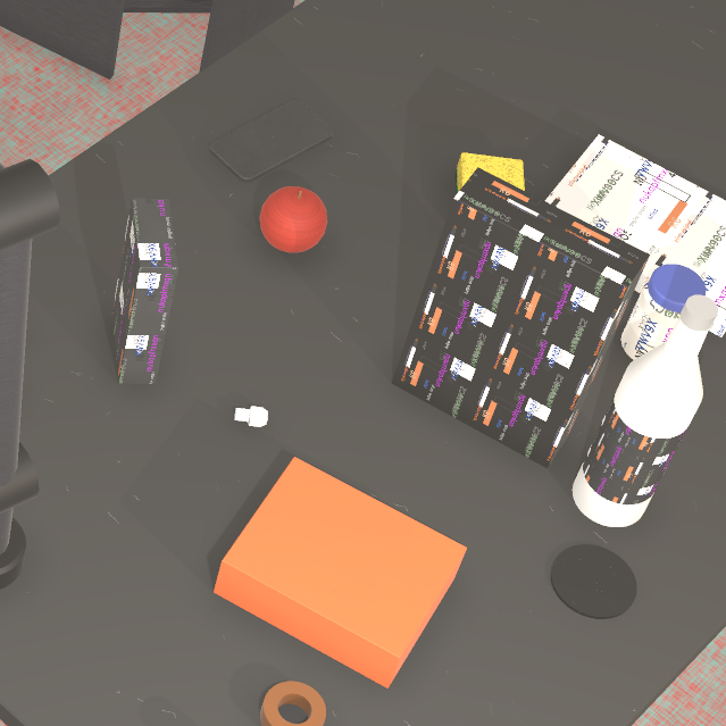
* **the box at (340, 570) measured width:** 19 cm.
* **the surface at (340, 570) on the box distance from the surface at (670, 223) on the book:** 66 cm.
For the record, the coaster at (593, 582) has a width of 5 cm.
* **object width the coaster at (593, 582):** 5 cm.
